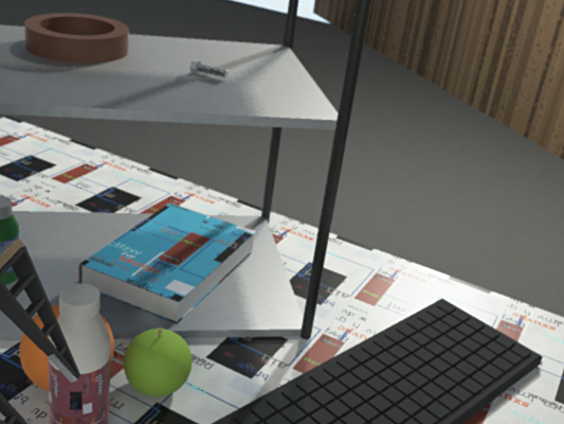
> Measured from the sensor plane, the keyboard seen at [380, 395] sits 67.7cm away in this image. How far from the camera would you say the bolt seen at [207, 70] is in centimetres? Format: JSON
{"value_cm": 72.4}
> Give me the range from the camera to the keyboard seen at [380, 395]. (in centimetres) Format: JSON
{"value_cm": 67.7}
